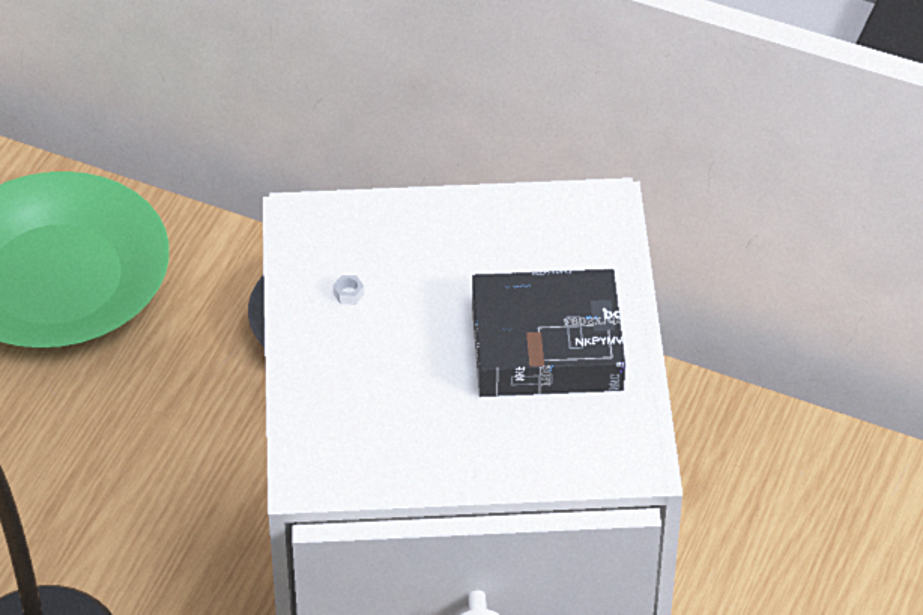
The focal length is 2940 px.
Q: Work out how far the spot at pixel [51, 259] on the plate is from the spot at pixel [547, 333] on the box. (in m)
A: about 0.71 meters
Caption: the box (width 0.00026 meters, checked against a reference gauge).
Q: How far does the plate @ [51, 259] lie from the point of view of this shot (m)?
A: about 2.29 meters
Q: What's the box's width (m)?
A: It looks closer to 0.08 meters, so I'd double-check that 0.00026 meters.
